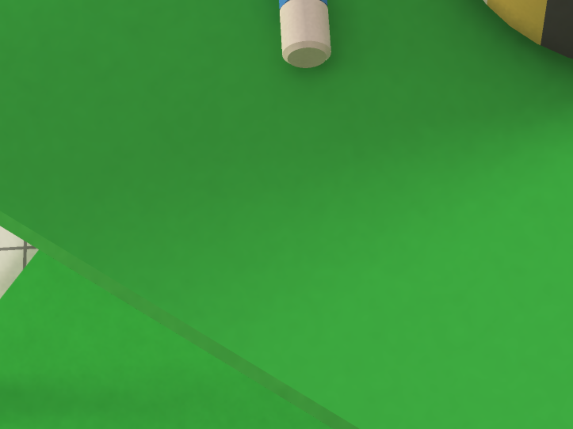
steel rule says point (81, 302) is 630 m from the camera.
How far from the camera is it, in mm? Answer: It looks closer to 631 mm, so I'd double-check that 630 m.
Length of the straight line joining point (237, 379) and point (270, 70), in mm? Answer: 266 mm
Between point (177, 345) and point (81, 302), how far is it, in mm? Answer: 40 mm
